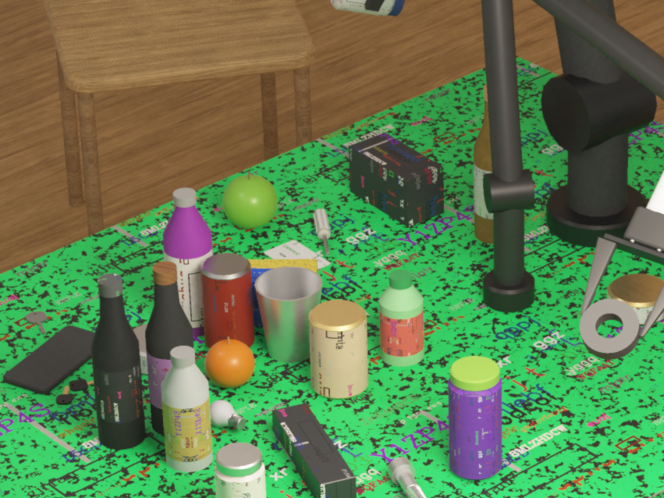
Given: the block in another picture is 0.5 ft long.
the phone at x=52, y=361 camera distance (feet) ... 12.9
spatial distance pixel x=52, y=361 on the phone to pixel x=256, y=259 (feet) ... 1.1
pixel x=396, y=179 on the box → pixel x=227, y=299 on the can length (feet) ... 1.4
